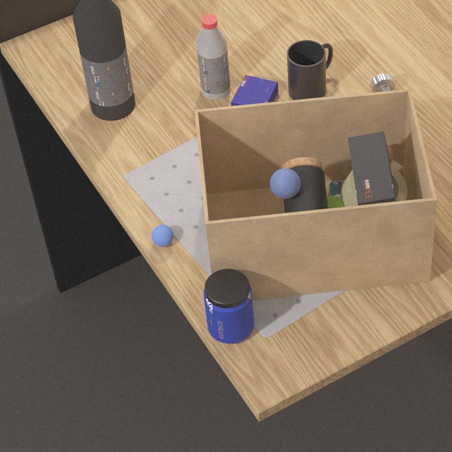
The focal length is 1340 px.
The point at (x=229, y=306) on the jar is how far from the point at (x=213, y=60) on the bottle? Roughly 0.59 metres in a straight line.
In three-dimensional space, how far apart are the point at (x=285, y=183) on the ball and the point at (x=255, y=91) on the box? Estimated: 0.42 metres.
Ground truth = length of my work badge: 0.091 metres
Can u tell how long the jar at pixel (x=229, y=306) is 0.13 metres end to end.
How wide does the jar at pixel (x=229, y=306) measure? My estimate is 0.08 metres.
